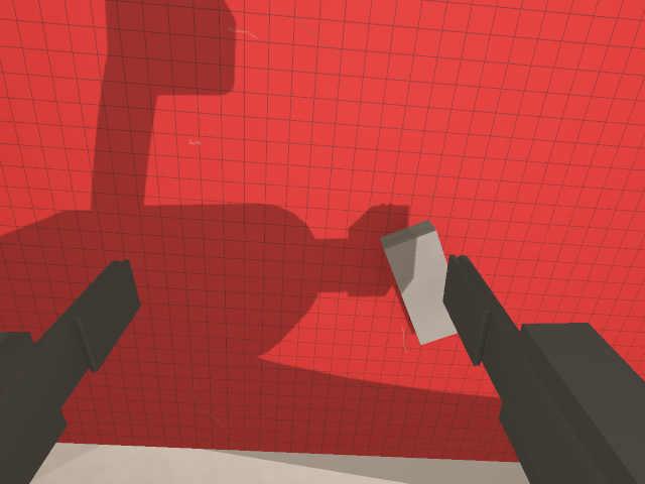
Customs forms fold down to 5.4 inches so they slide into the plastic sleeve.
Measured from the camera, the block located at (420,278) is 8.1 inches away.
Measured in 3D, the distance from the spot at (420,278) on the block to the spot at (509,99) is 3.6 inches.
